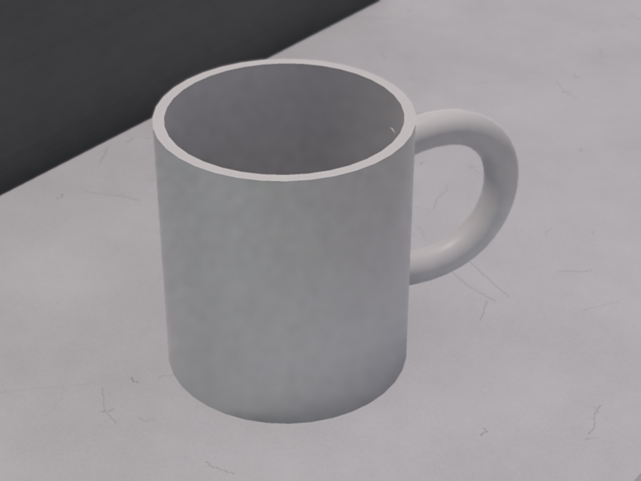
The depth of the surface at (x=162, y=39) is 52.9cm.
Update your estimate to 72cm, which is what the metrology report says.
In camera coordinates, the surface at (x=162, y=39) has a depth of 72cm.
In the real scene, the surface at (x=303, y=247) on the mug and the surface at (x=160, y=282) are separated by 13.4cm, point to point.
